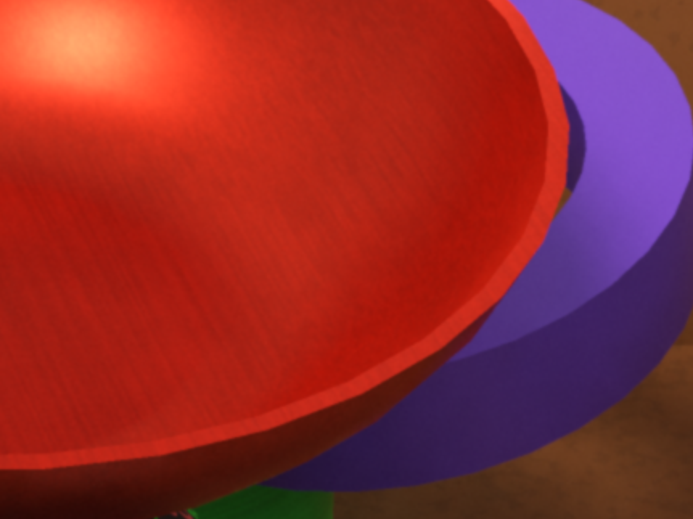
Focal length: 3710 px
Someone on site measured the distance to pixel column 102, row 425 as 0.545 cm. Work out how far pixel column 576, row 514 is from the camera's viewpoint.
0.696 m.

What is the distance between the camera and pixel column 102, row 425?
Roughly 0.545 m. The 0.545 cm figure must have the wrong number or unit.

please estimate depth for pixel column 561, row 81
0.634 m.

